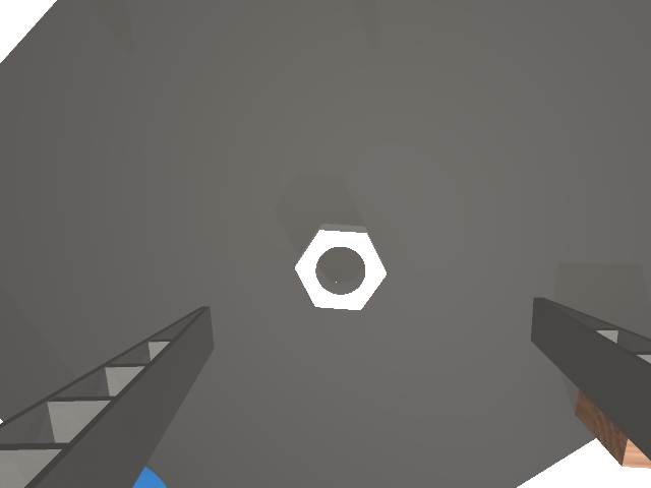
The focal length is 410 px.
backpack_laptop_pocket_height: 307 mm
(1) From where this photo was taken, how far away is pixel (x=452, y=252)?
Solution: I'd say 212 mm.
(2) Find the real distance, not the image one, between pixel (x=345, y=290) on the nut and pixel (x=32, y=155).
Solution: Straight line: 177 mm.
